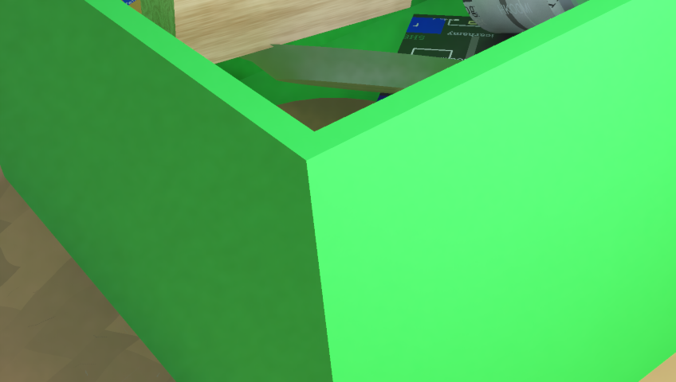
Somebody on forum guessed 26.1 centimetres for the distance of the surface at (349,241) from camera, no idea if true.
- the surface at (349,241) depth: 26.4 centimetres
